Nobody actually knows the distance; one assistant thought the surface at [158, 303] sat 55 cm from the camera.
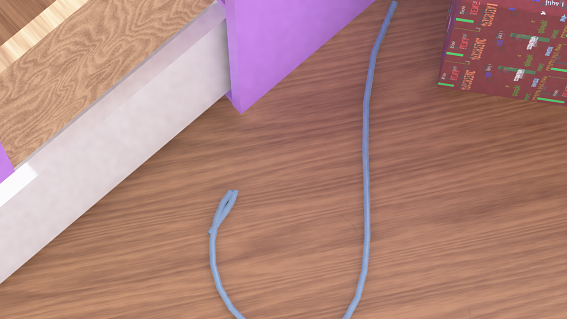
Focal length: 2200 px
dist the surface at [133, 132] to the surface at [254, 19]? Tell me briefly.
Close to 9.7 cm.
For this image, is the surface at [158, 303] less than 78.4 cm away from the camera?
no
